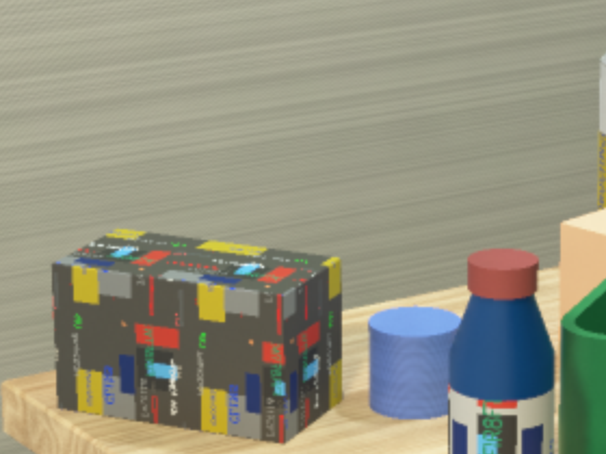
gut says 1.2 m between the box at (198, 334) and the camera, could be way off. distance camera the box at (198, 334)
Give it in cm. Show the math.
Actual span ≈ 9.6 cm
Endpoints: (184, 426), (209, 240)
Apparent span = √((209 − 184)² + (426 − 240)²) = 188 px
Focal length ≈ 2710 px
Depth = focal length × actual span ÷ apparent span = 2710 × 9.6 ÷ 188 = 138.4 cm
